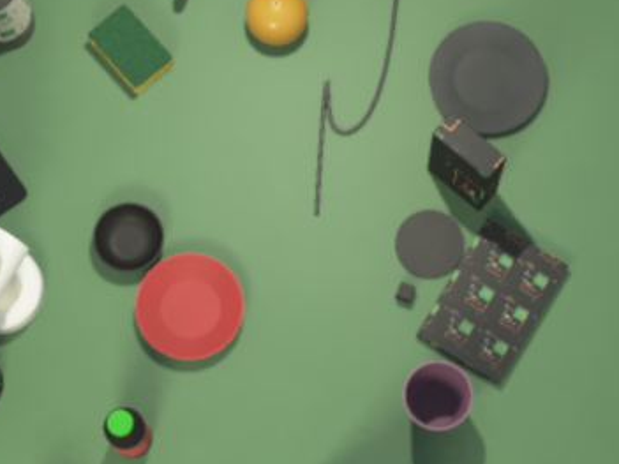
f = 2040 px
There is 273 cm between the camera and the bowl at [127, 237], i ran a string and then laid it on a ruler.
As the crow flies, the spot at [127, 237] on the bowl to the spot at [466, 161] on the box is 48 cm.
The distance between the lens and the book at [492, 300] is 269 cm.
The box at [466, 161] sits 256 cm from the camera.
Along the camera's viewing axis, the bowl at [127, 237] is 273 cm out.
